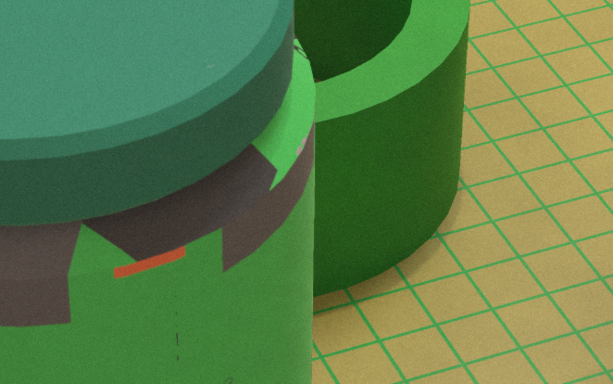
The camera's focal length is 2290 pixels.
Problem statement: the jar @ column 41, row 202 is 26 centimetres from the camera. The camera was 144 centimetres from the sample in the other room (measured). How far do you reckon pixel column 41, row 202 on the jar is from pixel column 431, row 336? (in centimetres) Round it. 17 centimetres
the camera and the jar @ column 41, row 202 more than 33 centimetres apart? No
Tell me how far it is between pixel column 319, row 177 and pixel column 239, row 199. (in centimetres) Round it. 13 centimetres
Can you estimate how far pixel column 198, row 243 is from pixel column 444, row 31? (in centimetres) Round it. 16 centimetres
